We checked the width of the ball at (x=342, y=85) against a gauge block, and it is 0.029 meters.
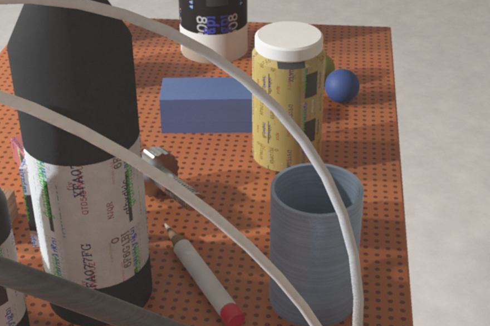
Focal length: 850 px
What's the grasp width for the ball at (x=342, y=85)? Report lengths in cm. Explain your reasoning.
True size = 2.9 cm, as given
So the width is 2.9 cm.
